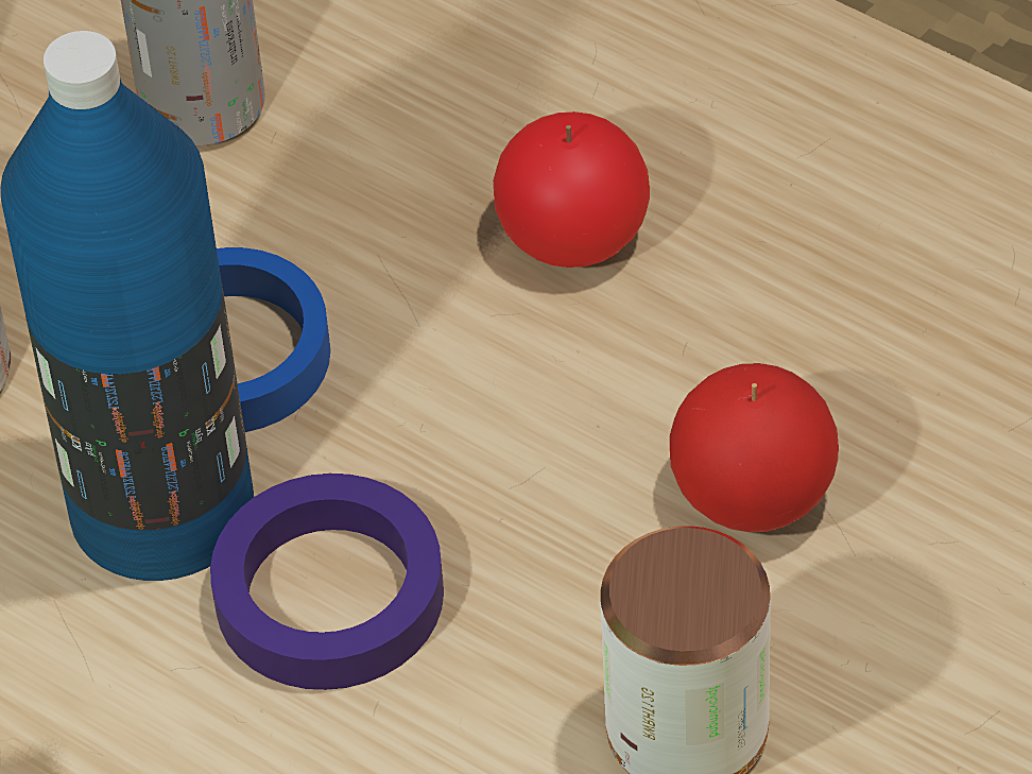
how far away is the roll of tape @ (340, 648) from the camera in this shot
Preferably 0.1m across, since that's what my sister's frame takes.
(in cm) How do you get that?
Actual size: about 10.5 cm
Endpoints: (213, 592), (441, 570)
Size in pixels = sqrt((441 - 213)^2 + (592 - 570)^2) = 229 px
Focal length: about 4020 px
Depth = focal length * actual size / size in pixels = 4020 * 10.5 / 229 = 184.3 cm
